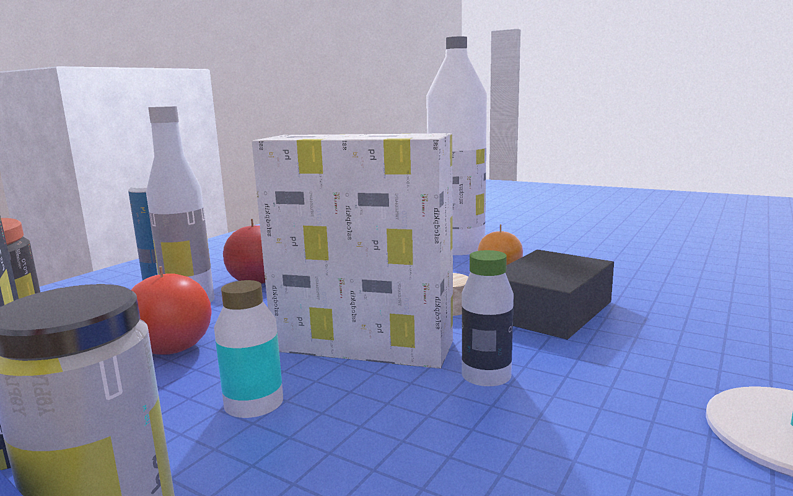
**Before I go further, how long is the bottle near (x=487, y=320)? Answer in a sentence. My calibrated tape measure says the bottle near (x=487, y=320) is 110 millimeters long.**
The overall length of the bottle near (x=487, y=320) works out to 110 millimeters.

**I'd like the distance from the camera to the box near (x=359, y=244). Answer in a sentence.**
The z-distance from the camera to the box near (x=359, y=244) is 482 millimeters.

